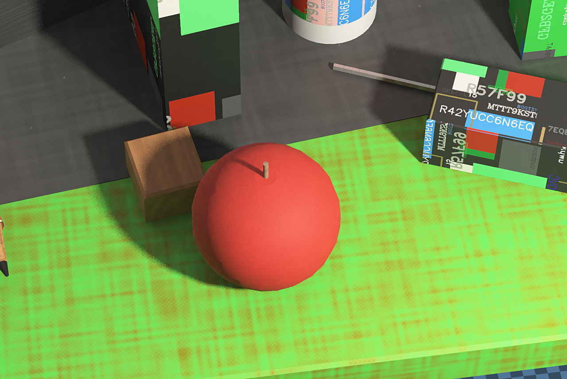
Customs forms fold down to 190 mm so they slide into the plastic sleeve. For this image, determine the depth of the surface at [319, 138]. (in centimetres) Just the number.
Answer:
98.9
